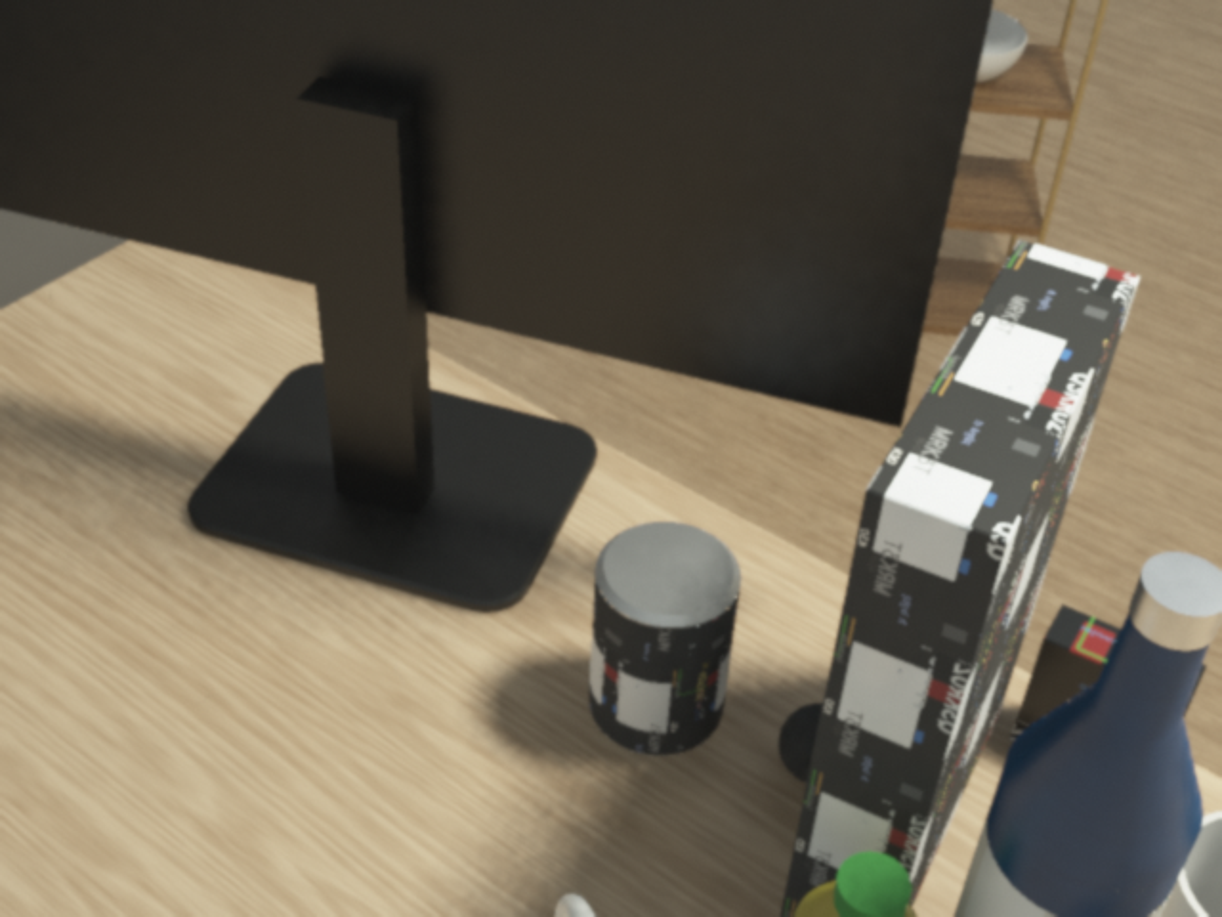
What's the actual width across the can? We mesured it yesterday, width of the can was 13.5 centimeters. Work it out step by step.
Physical size ≈ 13.5 cm (your figure)
There's nothing to calculate: the width is 13.5 cm.
